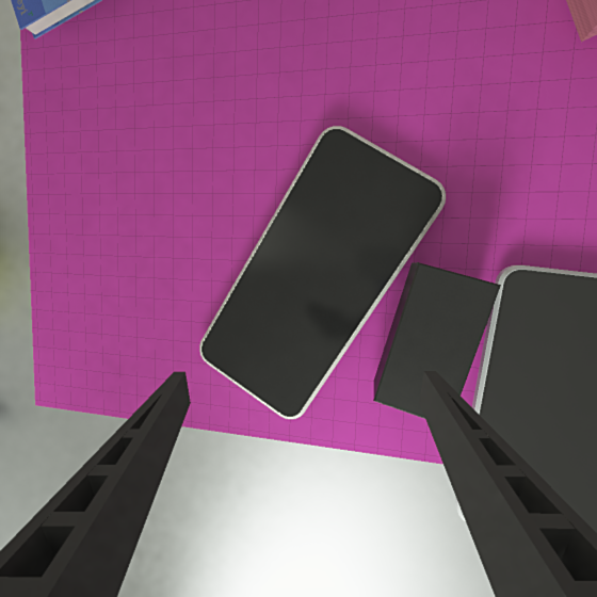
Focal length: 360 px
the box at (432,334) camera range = 0.16 m
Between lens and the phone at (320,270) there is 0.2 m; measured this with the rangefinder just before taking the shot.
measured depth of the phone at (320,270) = 0.2 m
